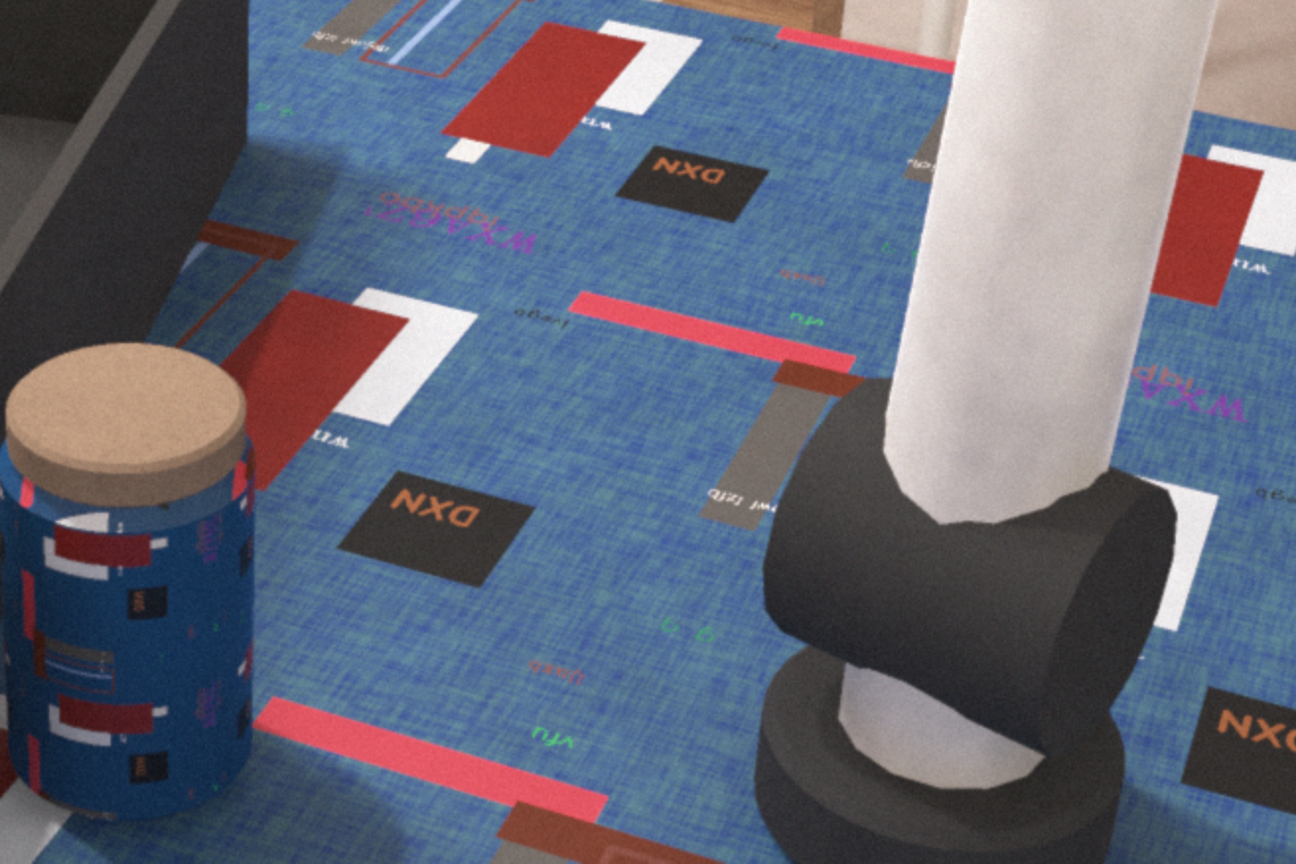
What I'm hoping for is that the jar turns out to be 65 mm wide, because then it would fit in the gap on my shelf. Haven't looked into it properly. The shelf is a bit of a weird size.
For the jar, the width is 73 mm.
